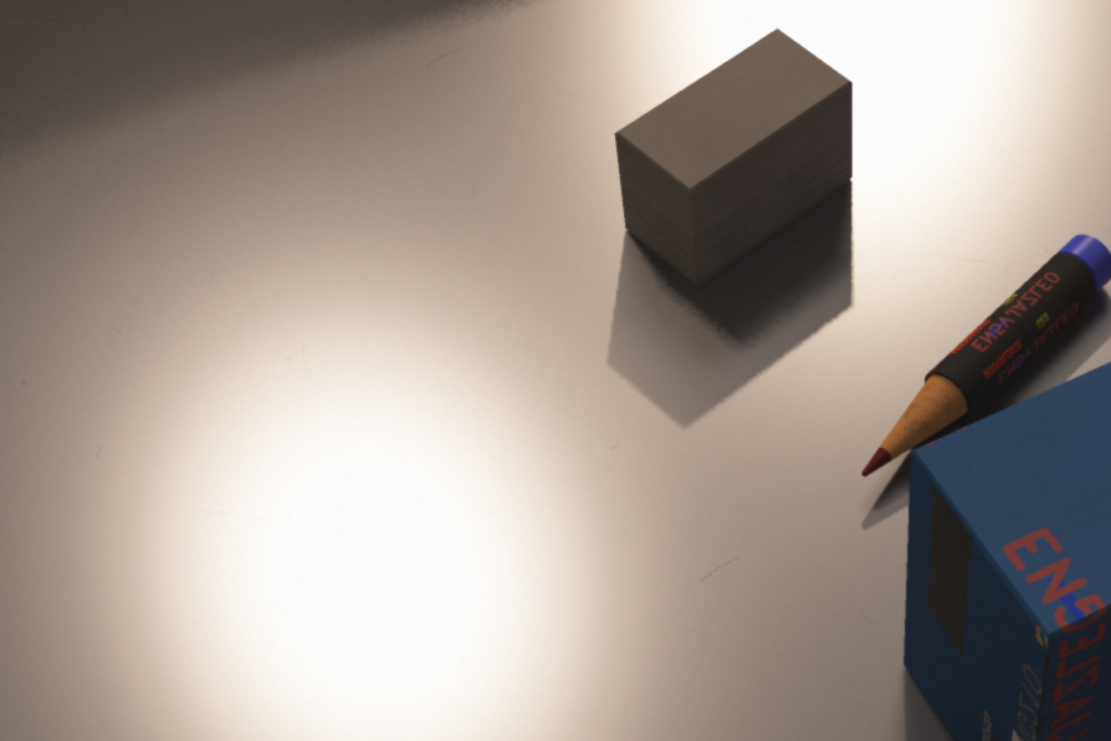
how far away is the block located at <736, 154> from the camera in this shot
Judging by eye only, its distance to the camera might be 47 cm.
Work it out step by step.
Physical size ≈ 8.2 cm
Edge pixels: (626, 229), (845, 77)
Size in pixels = √((845 − 626)² + (229 − 77)²) = 267 px
Focal length ≈ 2330 px
Depth = focal length × physical size ÷ size in pixels = 2330 × 8.2 ÷ 267 = 71.6 cm
